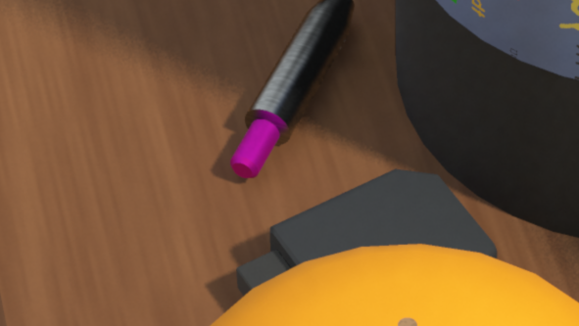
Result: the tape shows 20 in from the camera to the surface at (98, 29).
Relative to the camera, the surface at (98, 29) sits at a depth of 20 in.
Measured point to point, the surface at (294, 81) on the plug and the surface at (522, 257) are 2 in apart.
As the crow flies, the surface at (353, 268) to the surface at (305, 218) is 3 in.
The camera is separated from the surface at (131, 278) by 18 in.
